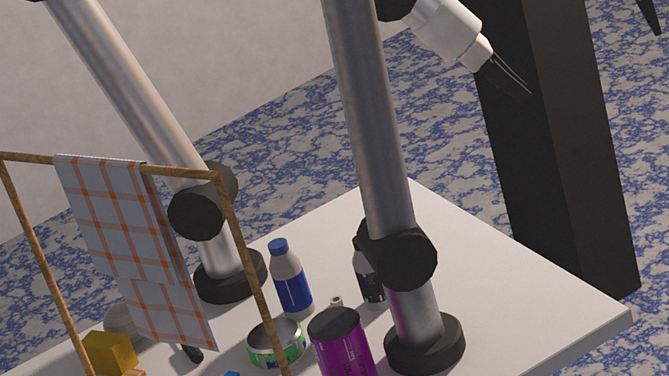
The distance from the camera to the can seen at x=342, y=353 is 1.98 metres.
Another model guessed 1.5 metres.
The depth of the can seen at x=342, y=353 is 1.98 metres.
